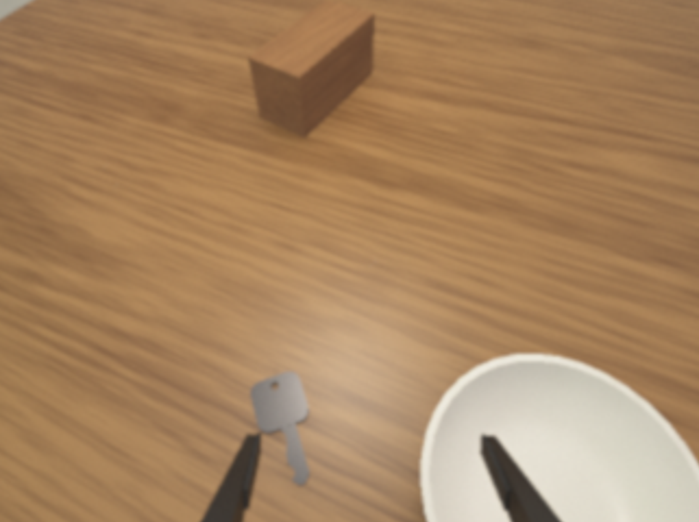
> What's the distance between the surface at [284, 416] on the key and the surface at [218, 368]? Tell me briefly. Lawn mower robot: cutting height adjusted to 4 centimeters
approx 4.3 centimeters
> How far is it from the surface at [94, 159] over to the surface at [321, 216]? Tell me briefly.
Straight line: 17.4 centimeters.
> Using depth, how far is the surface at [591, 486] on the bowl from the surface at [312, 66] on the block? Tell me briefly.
Roughly 27.1 centimeters.
